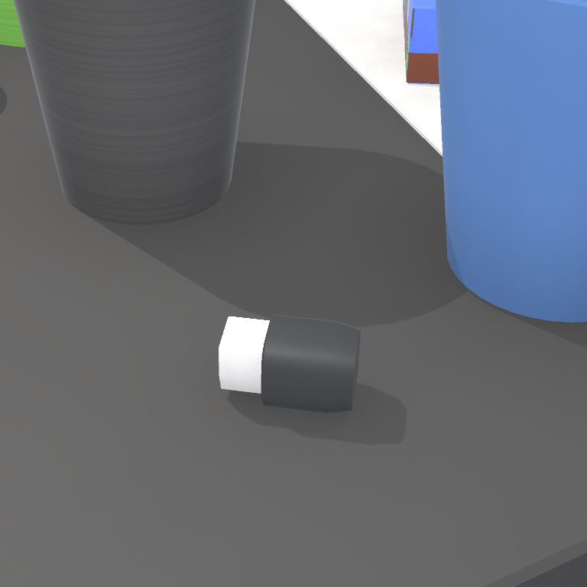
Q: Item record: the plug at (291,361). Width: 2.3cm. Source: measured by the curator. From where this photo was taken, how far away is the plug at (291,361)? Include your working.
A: Actual size = 2.3 cm (as stated)
Edge pixels: (283, 407), (293, 316)
Size in the image = √((293 - 283)² + (407 - 316)²) = 92 px
Focal length ≈ 1220 px
Depth = focal length × actual size / size in the image = 1220 × 2.3 / 92 = 30.5 cm
